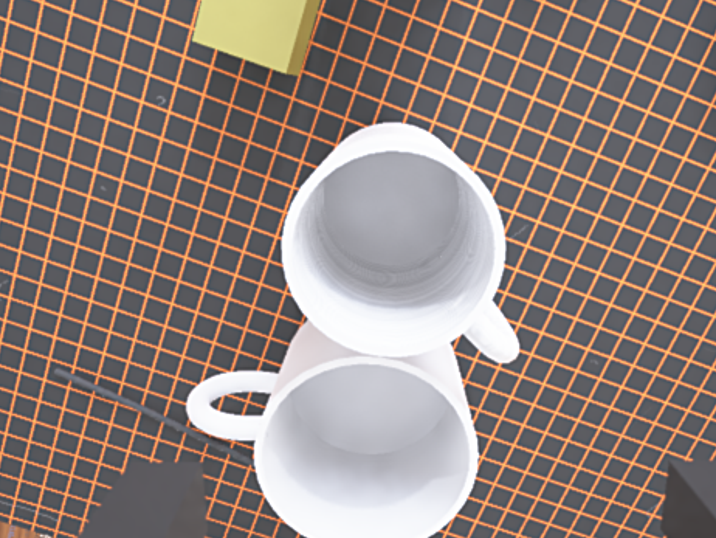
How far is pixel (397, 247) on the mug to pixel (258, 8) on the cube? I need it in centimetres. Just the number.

12.2

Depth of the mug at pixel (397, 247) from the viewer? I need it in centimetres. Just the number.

30.3

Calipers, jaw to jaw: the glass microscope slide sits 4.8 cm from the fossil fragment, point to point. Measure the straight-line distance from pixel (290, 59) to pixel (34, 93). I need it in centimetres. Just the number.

13

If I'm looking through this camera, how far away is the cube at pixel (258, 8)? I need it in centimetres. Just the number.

24.5

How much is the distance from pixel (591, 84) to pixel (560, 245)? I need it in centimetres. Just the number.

7.6

